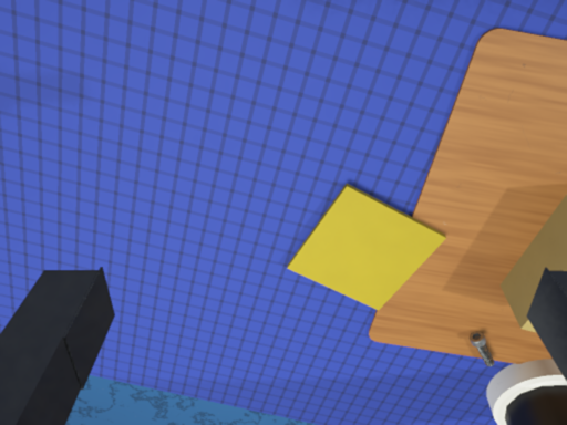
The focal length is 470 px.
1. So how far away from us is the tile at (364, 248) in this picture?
Around 34.9 cm
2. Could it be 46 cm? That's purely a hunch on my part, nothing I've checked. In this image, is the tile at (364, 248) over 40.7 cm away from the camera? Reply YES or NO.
NO
